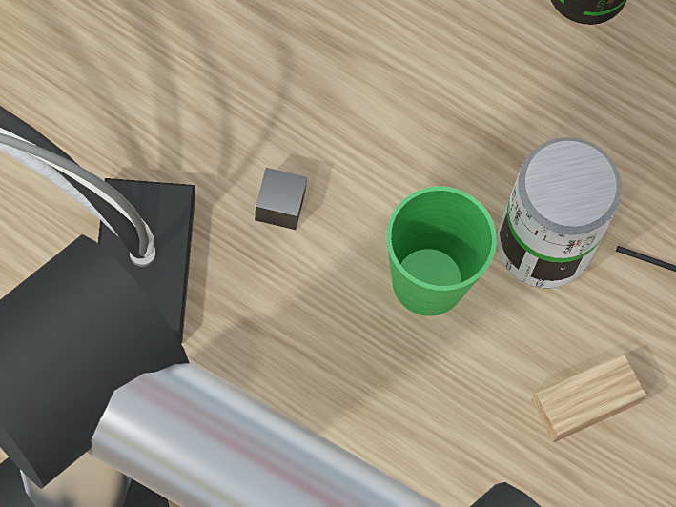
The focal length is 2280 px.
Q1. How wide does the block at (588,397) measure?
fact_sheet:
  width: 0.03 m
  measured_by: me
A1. 0.03 m

